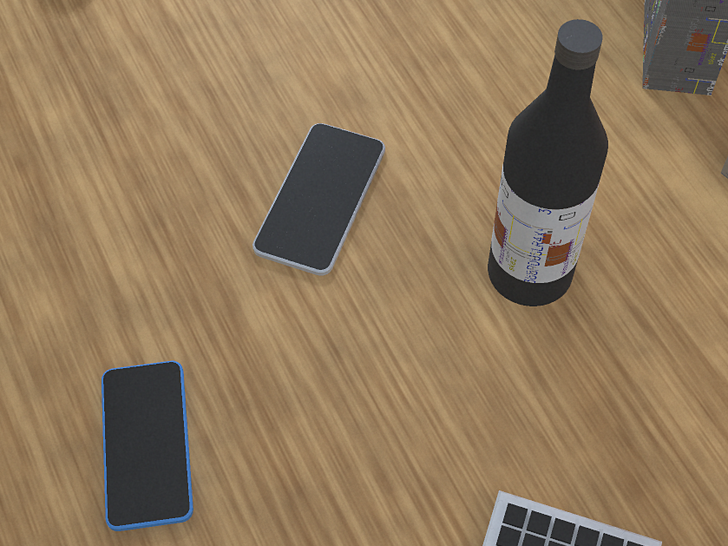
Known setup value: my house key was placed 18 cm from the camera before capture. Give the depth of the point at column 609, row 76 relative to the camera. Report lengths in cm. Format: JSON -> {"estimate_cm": 116.3}
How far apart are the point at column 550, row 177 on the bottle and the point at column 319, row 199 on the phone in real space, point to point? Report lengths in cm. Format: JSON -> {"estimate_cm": 27.6}
